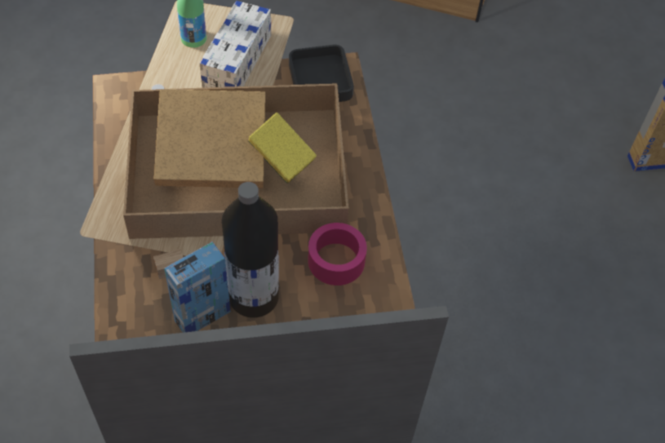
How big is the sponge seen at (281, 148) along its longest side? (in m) 0.11 meters
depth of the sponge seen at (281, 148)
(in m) 1.71 meters
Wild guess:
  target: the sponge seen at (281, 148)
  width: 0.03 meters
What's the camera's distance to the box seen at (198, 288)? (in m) 1.52 meters
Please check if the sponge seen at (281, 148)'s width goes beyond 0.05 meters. yes
